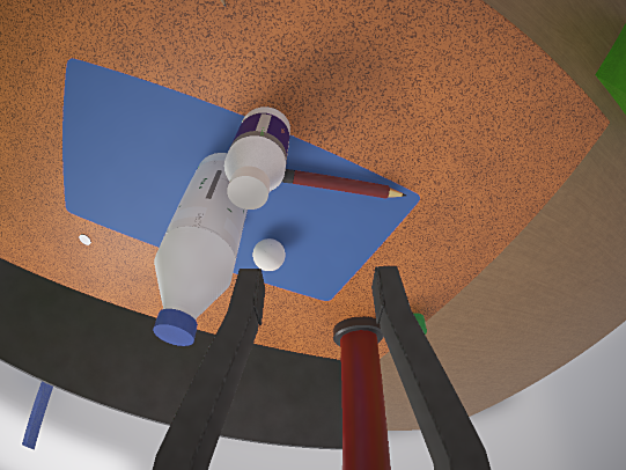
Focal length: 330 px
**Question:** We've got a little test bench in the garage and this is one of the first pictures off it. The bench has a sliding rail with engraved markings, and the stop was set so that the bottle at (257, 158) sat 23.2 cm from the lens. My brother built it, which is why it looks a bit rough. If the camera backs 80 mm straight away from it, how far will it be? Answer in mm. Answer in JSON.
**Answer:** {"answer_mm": 312}

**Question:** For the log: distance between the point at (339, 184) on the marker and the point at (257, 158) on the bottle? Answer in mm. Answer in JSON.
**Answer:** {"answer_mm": 123}

